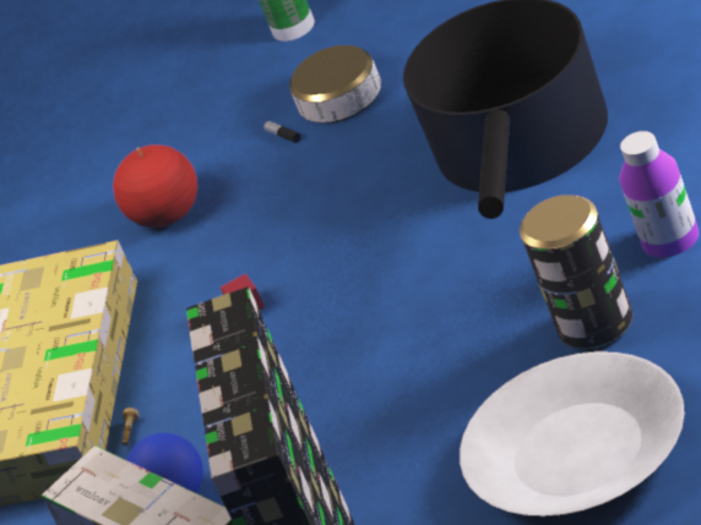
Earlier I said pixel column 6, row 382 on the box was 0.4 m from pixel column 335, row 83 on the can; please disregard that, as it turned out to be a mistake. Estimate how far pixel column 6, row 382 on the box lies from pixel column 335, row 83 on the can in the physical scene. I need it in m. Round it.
0.5 m
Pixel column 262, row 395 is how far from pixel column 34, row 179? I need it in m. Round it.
0.9 m
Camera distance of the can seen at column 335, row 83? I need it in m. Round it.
3.1 m
